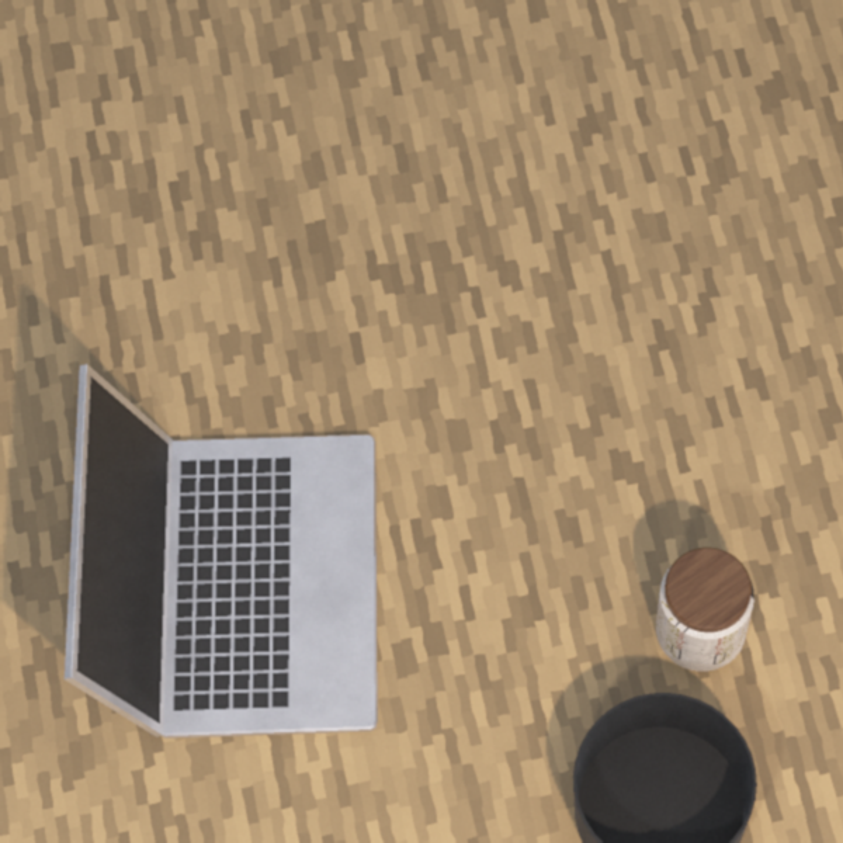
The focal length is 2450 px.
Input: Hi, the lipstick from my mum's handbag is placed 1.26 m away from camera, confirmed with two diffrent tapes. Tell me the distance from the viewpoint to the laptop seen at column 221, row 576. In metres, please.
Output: approximately 2.42 m
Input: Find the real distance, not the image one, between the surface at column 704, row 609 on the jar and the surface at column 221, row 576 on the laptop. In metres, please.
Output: approximately 0.49 m
